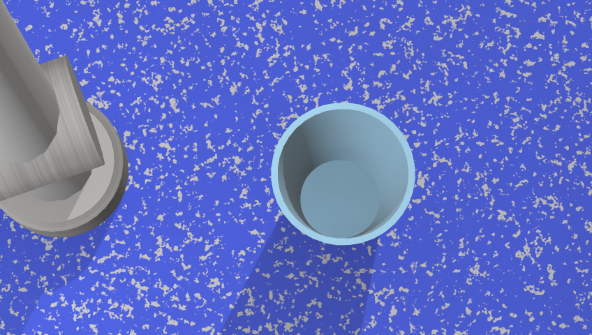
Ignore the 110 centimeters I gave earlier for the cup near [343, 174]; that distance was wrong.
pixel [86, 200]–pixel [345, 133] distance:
13.2 centimeters.
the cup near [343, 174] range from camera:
92.9 centimeters.
